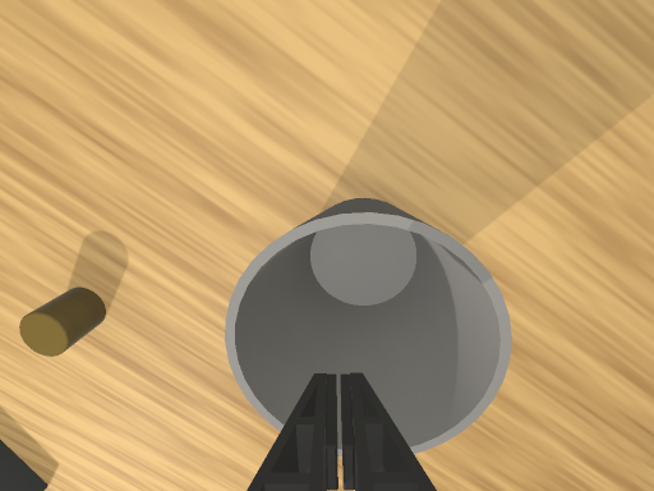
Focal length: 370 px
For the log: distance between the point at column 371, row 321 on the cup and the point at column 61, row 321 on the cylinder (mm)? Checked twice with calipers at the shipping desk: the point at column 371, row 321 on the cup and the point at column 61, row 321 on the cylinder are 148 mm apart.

148

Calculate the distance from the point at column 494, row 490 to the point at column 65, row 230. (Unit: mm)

284

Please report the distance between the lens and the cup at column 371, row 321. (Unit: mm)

174

